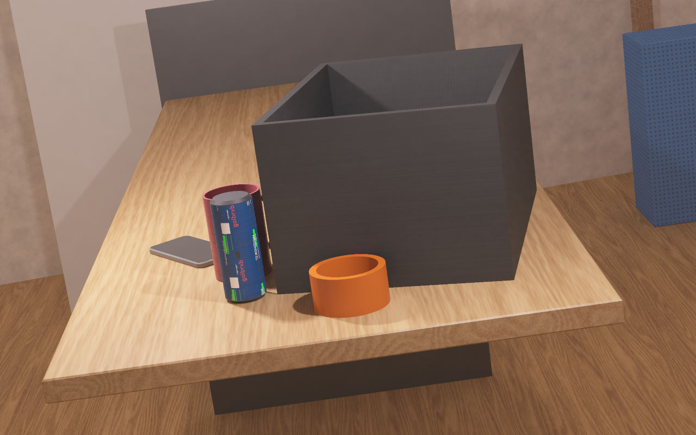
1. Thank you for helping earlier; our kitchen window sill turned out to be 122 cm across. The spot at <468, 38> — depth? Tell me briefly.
That's 482 cm.
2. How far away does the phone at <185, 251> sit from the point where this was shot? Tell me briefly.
The camera is 198 cm from the phone at <185, 251>.
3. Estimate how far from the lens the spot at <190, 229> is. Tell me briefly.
Approximately 212 cm.
